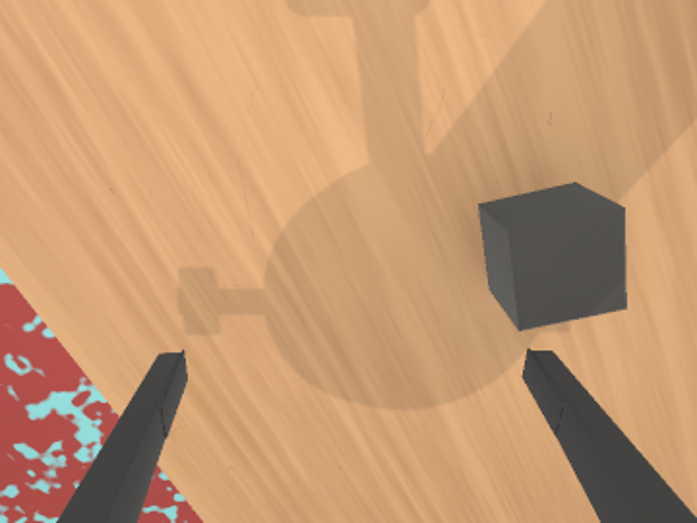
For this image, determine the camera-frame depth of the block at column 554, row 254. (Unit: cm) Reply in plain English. The z-distance from the camera to the block at column 554, row 254 is 14.1 cm.
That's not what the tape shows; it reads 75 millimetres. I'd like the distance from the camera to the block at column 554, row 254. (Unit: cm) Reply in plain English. Along the camera's viewing axis, the block at column 554, row 254 is 7.5 cm out.
